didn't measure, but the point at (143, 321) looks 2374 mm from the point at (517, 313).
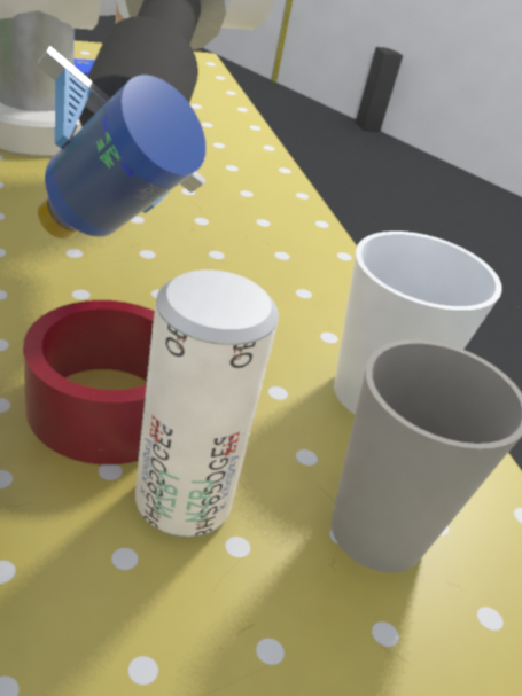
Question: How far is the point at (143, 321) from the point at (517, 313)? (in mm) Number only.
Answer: 1983

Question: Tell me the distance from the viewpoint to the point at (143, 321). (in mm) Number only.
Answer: 427

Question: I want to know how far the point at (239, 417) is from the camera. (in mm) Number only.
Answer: 311

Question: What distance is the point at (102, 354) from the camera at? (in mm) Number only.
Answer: 445

